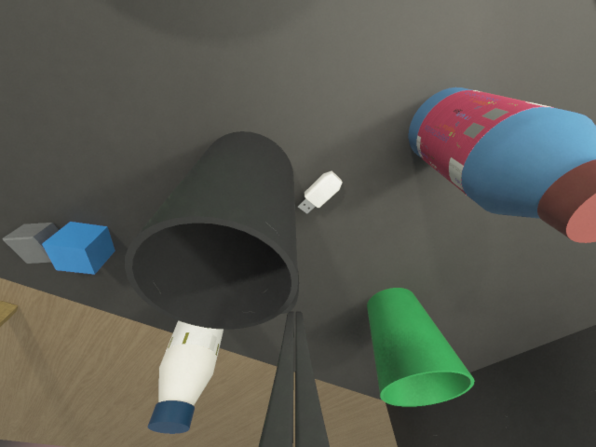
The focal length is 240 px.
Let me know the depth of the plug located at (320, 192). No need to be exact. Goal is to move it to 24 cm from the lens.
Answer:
about 20 cm
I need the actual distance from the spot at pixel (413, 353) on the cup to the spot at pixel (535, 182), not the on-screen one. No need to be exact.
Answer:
about 19 cm
